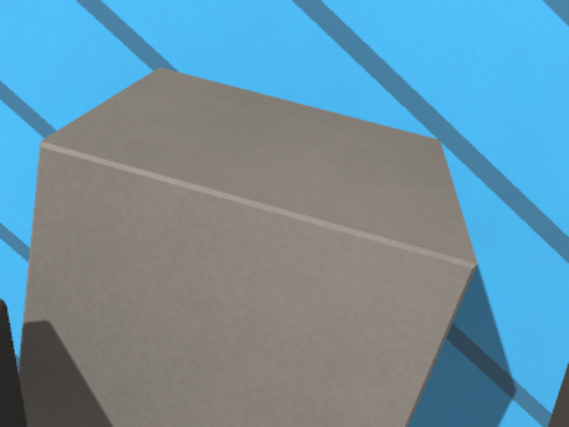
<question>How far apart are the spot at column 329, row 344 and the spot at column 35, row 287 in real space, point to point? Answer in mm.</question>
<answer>approx. 38 millimetres</answer>
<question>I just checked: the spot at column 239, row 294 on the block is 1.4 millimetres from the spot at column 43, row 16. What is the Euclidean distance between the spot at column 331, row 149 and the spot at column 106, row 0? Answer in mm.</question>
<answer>approx. 51 millimetres</answer>
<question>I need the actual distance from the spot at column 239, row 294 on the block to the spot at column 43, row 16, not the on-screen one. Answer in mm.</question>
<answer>That 1.4 millimetres doesn't fit this picture. I'd estimate 72 millimetres.</answer>
